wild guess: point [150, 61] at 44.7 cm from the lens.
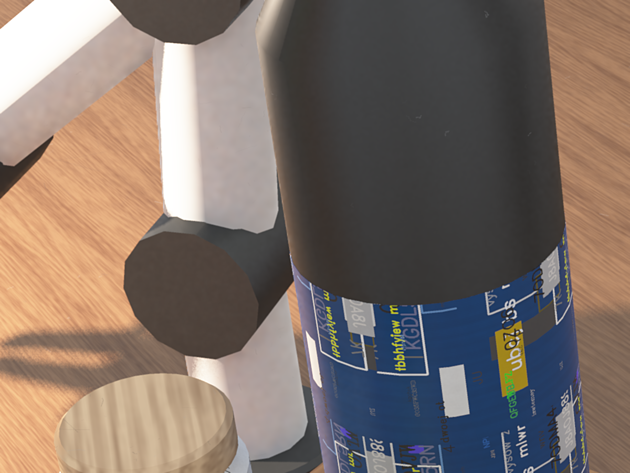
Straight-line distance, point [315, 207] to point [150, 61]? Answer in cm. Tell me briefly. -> Estimated: 171.5 centimeters.
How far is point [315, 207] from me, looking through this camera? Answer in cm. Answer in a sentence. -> It's roughly 76.5 centimeters from the lens.
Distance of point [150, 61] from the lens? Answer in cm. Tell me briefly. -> Roughly 246.5 centimeters.
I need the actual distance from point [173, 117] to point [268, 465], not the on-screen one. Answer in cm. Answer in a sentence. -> That's roughly 27.4 centimeters.
